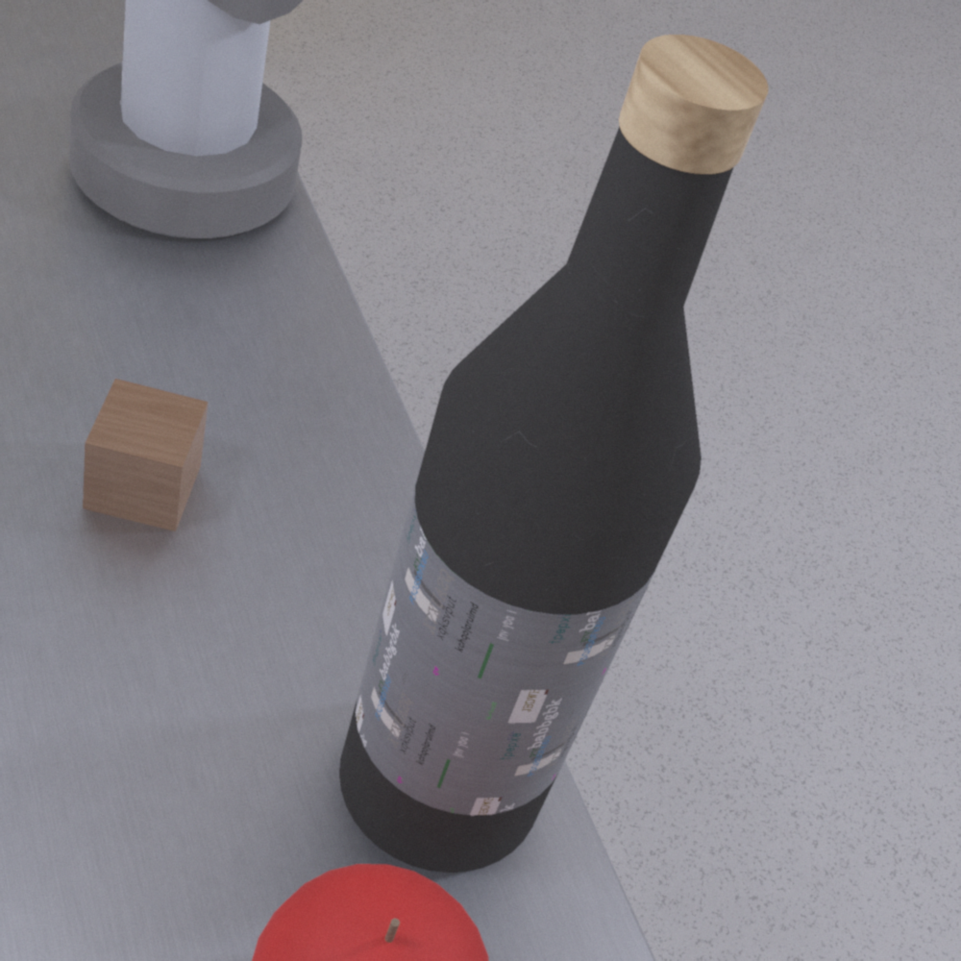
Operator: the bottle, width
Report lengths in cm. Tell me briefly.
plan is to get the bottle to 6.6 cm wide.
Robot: Measured across, the bottle comes to 7.3 centimeters.
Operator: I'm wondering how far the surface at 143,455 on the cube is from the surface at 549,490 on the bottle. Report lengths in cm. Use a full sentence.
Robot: Measured in 3D, the distance from the surface at 549,490 on the bottle to the surface at 143,455 on the cube is 23.9 centimeters.
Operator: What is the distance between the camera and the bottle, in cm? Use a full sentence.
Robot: In camera coordinates, the bottle has a depth of 38 centimeters.
